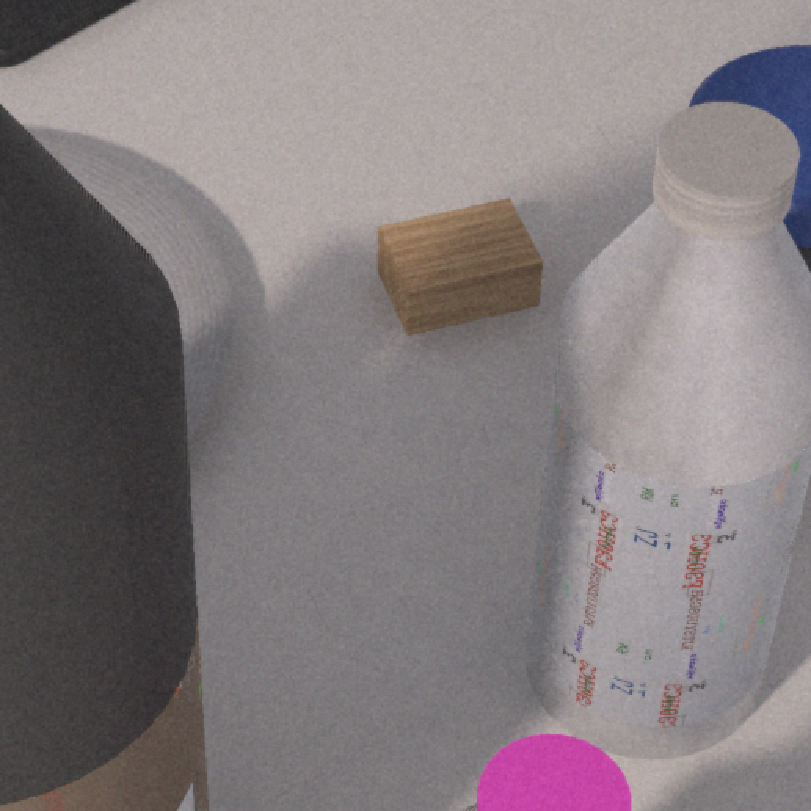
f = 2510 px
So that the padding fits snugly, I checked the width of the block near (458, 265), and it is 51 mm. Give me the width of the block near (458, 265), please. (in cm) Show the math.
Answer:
True span ≈ 5.1 cm (as stated)
No estimate is needed, so the answer is 5.1 cm.
